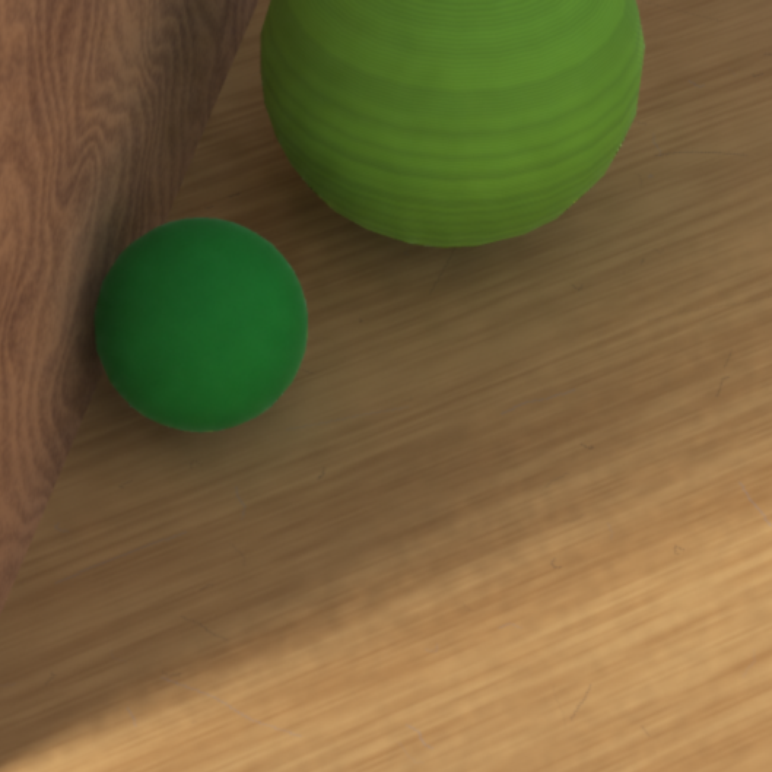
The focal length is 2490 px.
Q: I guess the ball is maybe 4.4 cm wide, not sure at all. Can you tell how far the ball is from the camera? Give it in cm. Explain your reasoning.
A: Actual size ~ 4.2 cm
Endpoints: (95, 324), (307, 324)
Size in the image = 307 - 95 = 212 px
Depth = focal length * actual size / size in the image = 2490 * 4.2 / 212 = 49.3 cm
